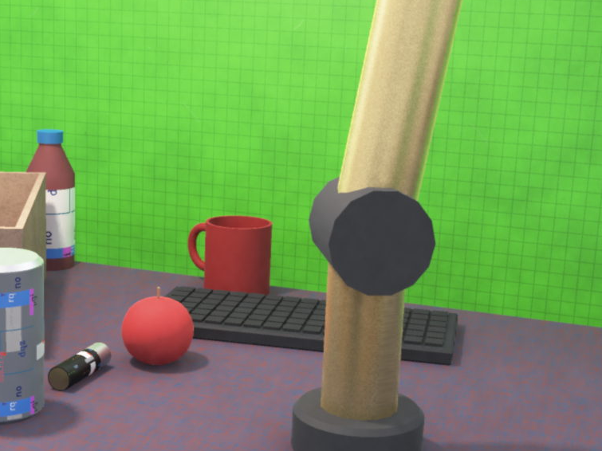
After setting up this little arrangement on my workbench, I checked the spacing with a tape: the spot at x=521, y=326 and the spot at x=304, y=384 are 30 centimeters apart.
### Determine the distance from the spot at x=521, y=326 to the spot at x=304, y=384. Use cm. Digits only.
30

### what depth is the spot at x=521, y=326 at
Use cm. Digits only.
110

